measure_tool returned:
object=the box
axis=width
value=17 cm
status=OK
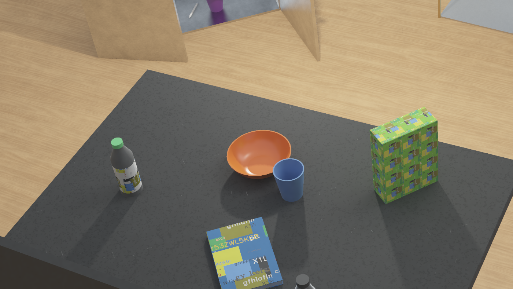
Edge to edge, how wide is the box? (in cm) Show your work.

Real size ≈ 17.0 cm (from the question)
Answer: 17.0 cm
